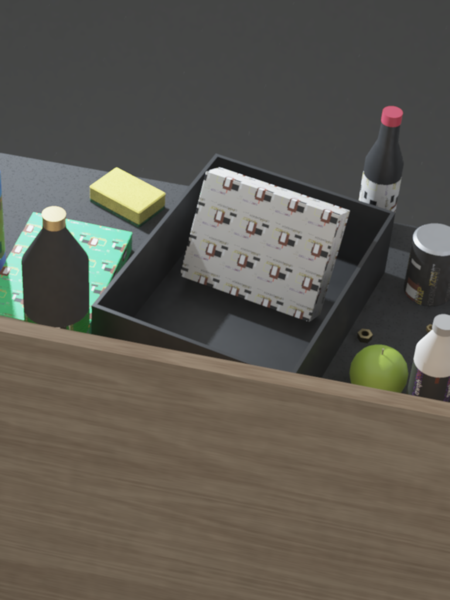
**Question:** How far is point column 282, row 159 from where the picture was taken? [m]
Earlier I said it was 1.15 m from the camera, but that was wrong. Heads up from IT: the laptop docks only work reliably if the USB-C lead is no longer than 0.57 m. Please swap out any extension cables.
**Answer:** 3.86 m.

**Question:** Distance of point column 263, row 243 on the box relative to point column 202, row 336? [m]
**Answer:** 0.16 m.

